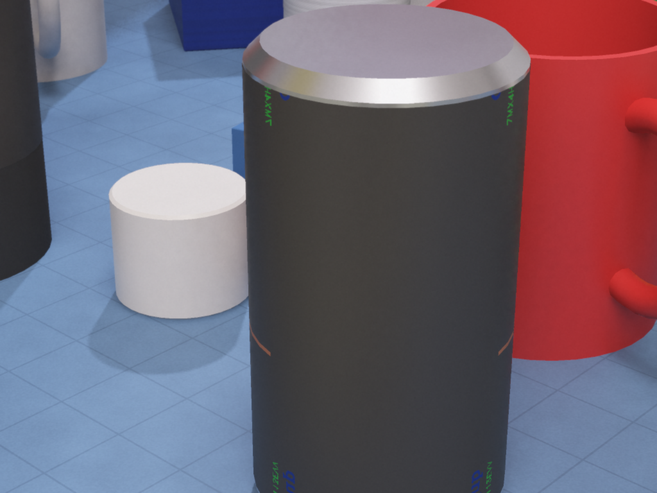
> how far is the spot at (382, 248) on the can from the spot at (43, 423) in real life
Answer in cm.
About 14 centimeters.
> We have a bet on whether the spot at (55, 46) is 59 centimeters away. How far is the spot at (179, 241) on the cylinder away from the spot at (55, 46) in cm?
About 23 centimeters.
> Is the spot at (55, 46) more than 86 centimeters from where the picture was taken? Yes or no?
No.
